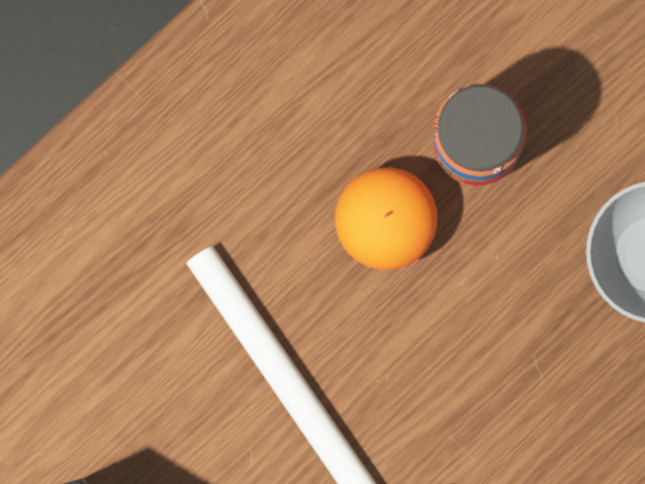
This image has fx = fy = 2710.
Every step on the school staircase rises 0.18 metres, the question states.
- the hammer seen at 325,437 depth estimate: 2.13 metres
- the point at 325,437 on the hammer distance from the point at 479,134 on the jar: 0.28 metres
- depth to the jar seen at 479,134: 2.04 metres
